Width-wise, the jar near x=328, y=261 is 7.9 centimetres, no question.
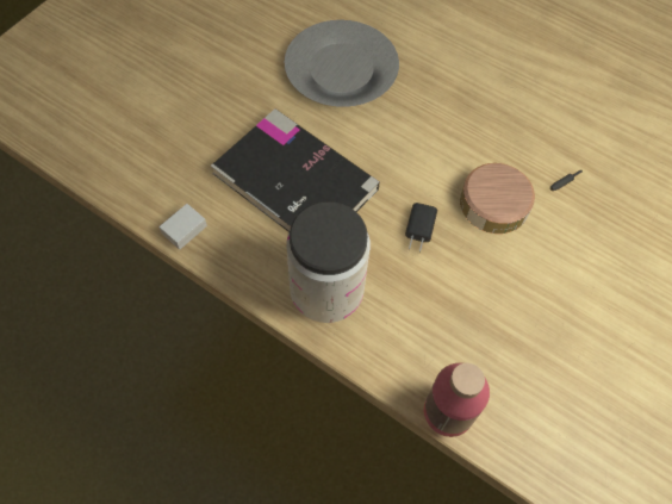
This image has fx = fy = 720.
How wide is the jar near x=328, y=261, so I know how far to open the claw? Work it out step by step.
Actual span = 7.9 cm (your figure)
There's nothing to calculate: the width is 7.9 cm.
